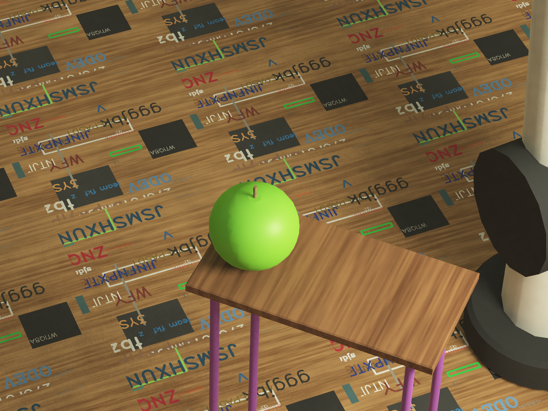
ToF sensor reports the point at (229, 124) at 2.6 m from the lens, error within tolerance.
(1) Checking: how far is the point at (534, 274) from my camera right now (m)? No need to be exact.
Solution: 2.2
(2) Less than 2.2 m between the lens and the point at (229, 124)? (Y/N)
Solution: N
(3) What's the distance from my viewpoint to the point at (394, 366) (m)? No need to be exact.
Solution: 2.3
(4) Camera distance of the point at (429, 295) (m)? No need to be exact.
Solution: 1.9
